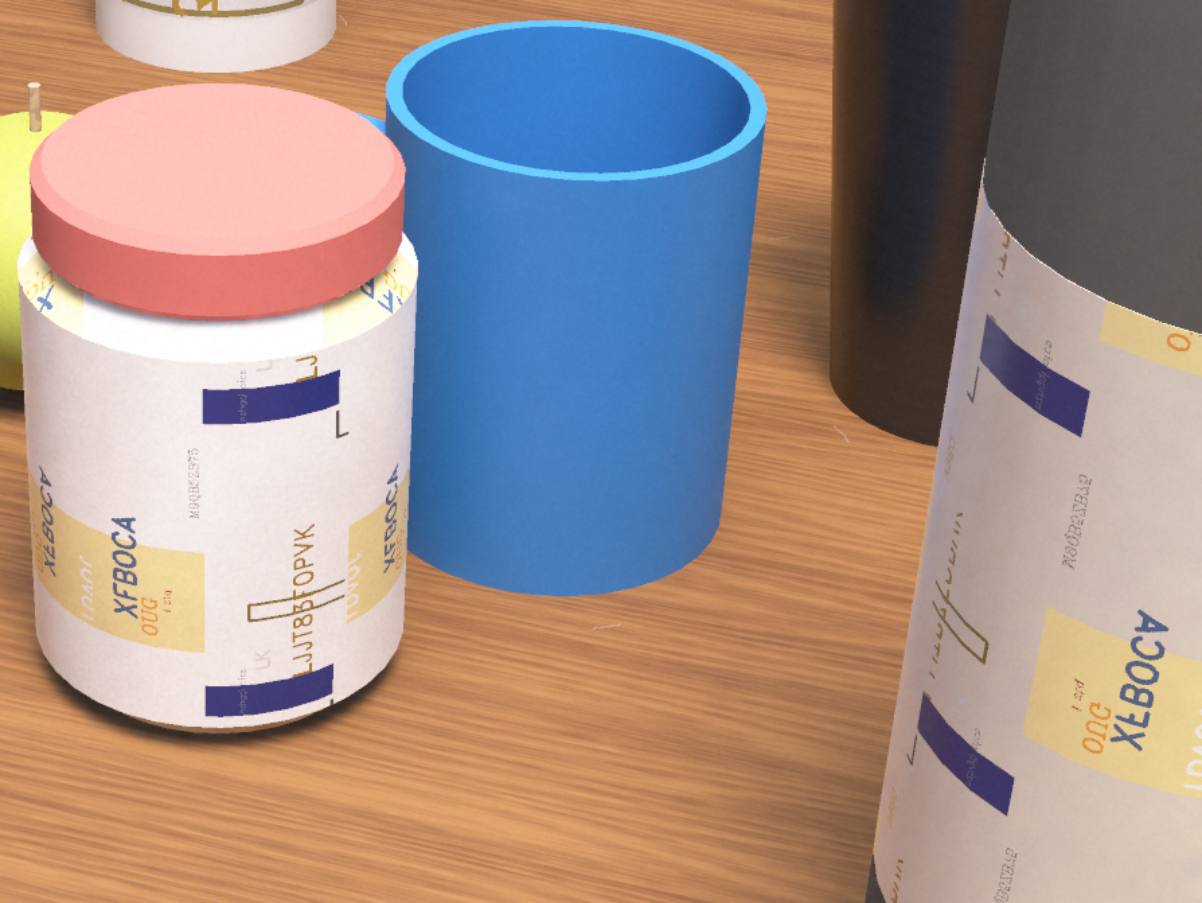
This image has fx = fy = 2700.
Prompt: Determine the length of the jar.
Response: approx. 11.4 cm

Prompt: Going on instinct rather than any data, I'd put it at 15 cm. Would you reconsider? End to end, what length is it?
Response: approx. 11.4 cm

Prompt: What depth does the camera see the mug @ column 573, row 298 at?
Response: approx. 48.8 cm

